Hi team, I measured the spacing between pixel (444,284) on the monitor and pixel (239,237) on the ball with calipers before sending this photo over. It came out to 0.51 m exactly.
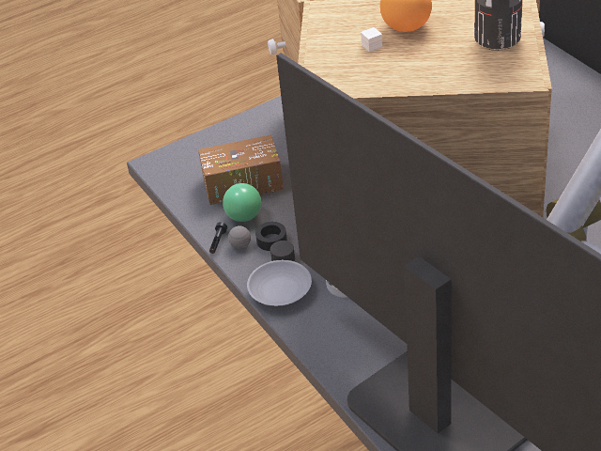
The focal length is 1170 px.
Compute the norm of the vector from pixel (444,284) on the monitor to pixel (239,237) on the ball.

0.51 m

